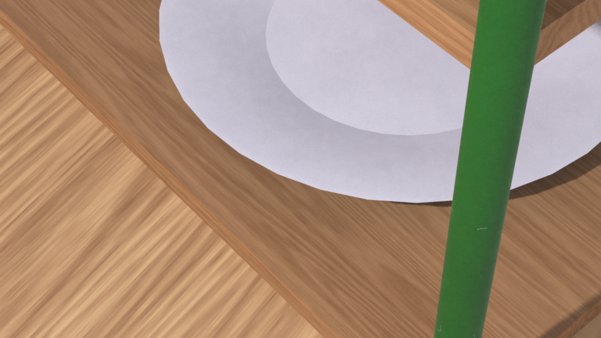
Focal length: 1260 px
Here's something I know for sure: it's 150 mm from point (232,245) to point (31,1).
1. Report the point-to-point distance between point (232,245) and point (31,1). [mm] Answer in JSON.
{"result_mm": 150}
